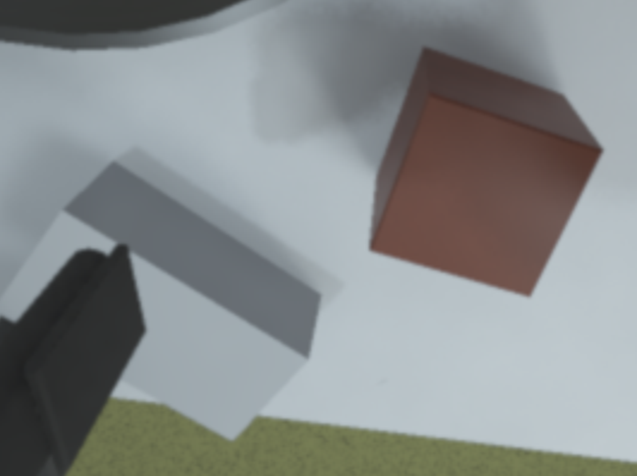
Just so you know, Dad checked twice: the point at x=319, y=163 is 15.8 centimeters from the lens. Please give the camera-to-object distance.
The distance from the camera to the point at x=319, y=163 is 15.8 centimeters.
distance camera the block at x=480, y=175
Measured from the camera, the block at x=480, y=175 is 11.7 centimeters away.
